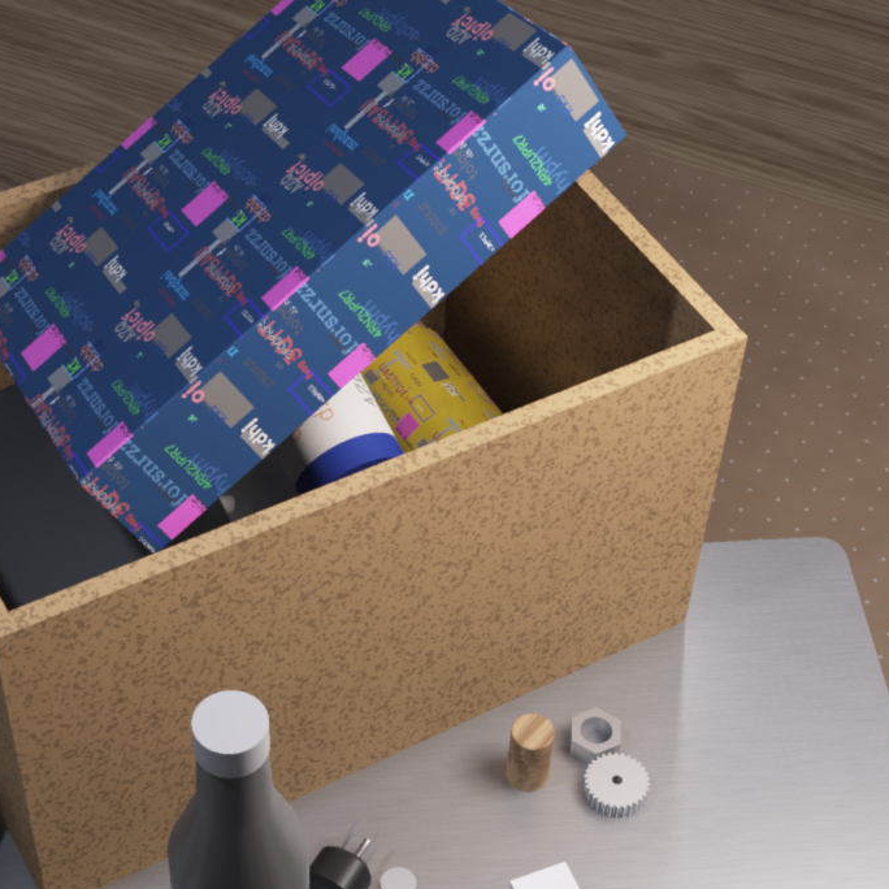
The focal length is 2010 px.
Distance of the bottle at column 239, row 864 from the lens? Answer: 82.3 centimetres
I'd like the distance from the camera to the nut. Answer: 106.2 centimetres
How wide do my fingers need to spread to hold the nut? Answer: 2.7 centimetres
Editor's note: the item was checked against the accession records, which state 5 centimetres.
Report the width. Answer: 5 centimetres
